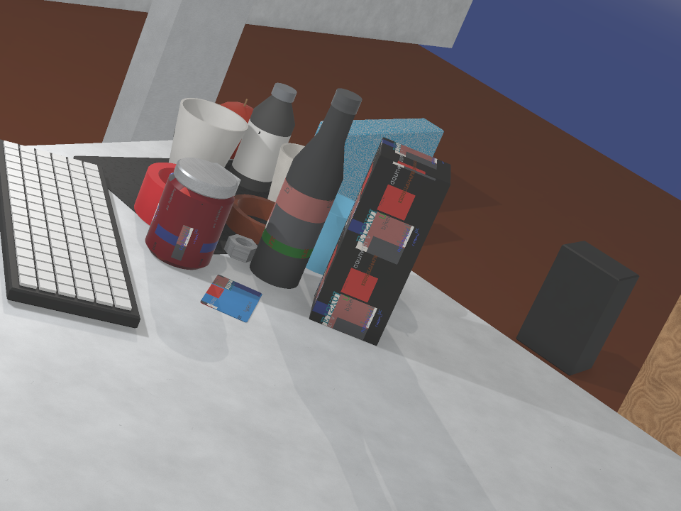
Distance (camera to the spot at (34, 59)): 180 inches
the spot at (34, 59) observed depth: 180 inches
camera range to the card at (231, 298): 61.8 inches
